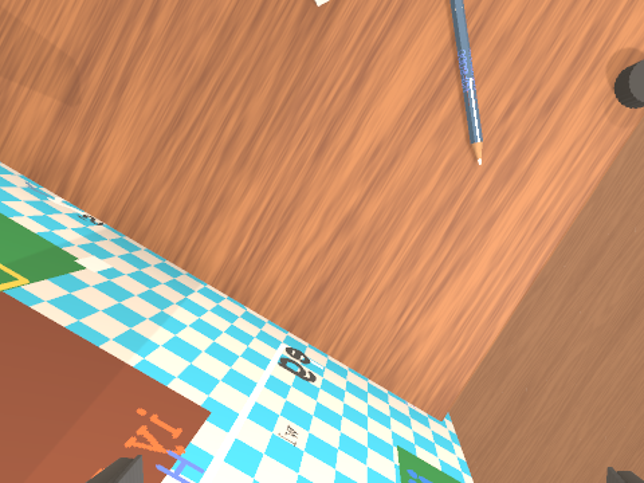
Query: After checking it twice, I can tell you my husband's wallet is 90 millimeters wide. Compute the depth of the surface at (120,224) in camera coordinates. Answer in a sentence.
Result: The depth is 327 millimeters.
